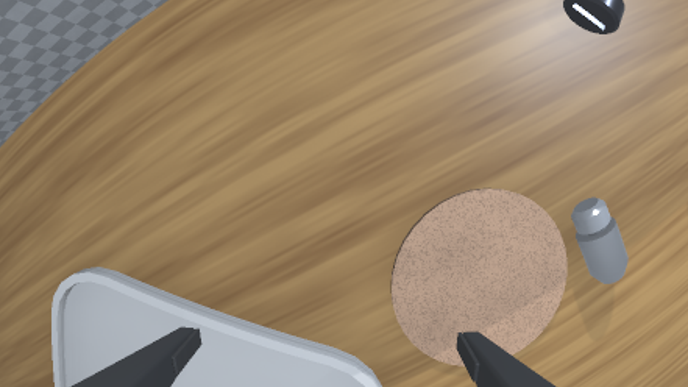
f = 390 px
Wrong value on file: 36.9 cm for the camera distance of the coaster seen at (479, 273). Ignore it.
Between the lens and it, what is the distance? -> 17.7 cm
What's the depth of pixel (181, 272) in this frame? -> 18.4 cm
